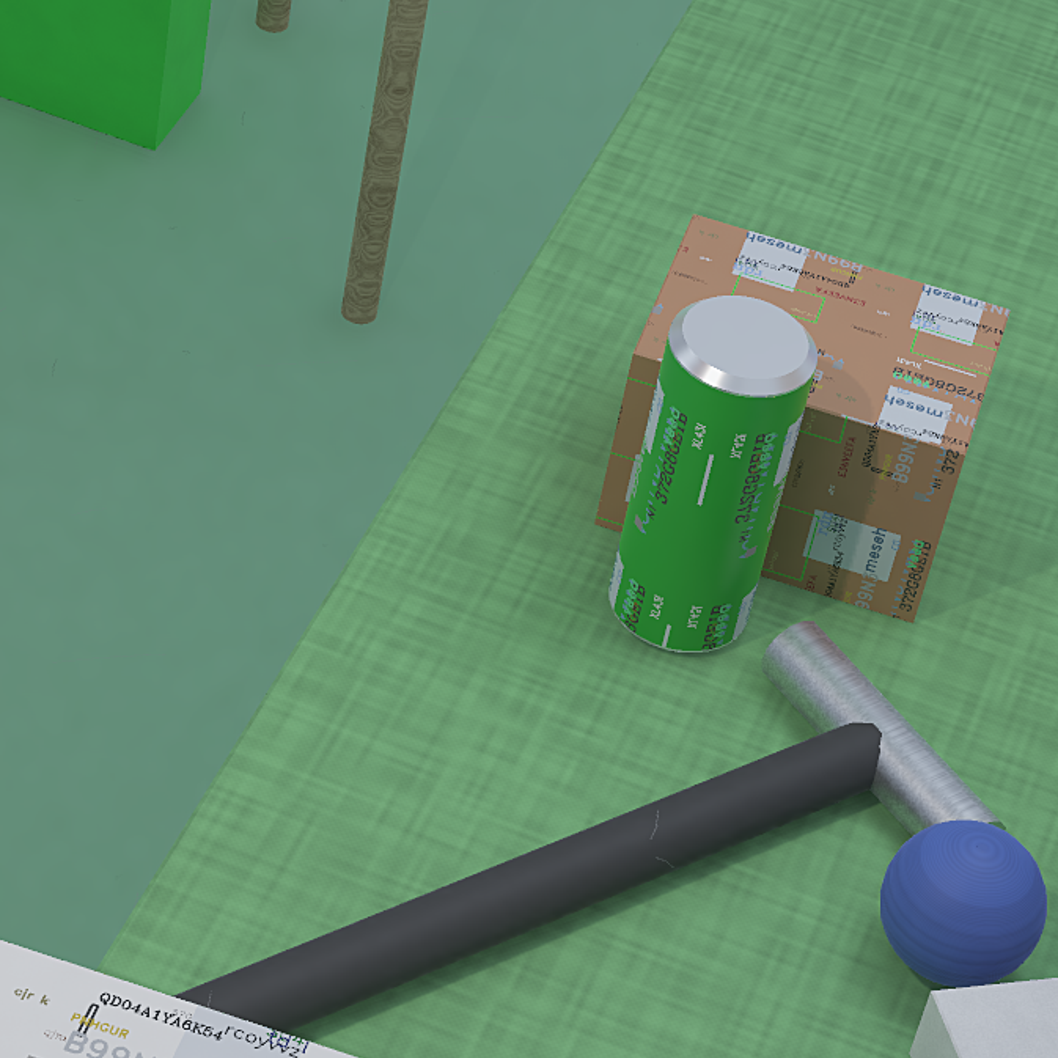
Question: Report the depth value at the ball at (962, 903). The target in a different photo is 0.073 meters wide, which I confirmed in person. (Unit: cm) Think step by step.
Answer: True span ~ 5.5 cm
Edge pixels: (881, 903), (1046, 903)
Span in pixels = 1046 - 881 = 165 px
Focal length ~ 3770 px
Distance from the camera = focal length * true span / span in pixels = 3770 * 5.5 / 165 = 125.7 cm
